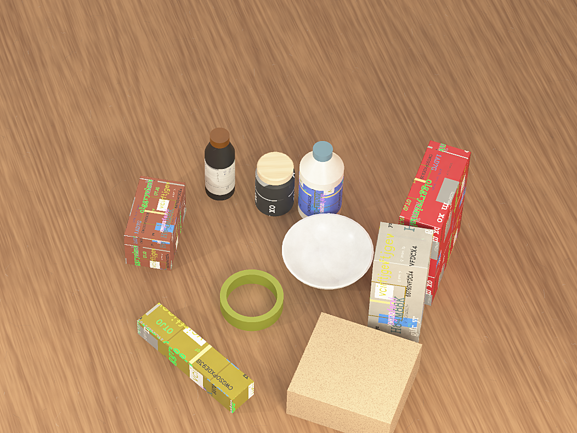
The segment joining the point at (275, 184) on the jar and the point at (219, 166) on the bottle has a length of 9 centimeters.
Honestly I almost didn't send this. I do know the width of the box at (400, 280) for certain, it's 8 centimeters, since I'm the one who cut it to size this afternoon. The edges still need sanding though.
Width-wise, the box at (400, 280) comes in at 8 centimeters.
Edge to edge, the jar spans 6 centimeters.
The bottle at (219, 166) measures 5 centimeters across.
